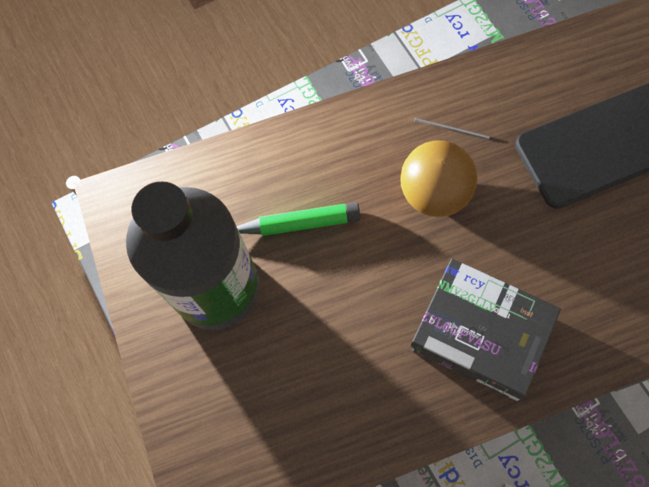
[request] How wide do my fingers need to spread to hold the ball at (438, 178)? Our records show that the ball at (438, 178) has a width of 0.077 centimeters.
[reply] 0.077 centimeters can't be right. It looks like about 5.5 centimeters.
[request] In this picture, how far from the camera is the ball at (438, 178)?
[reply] 49.5 centimeters.
